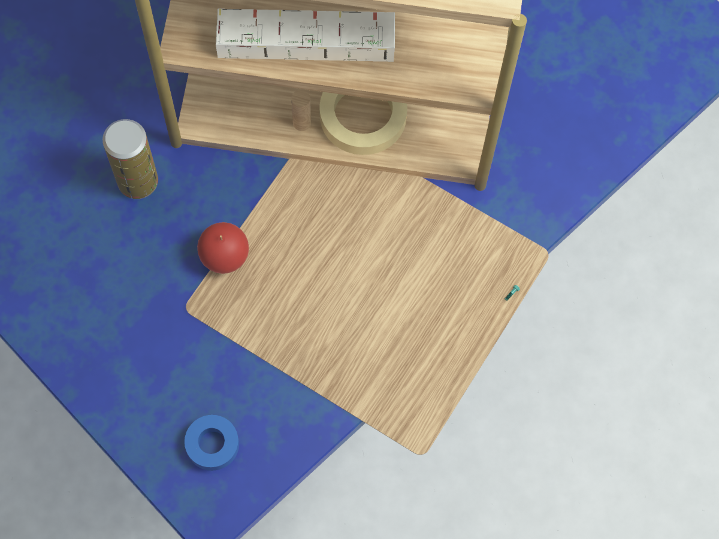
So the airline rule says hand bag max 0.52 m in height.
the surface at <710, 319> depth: 2.6 m
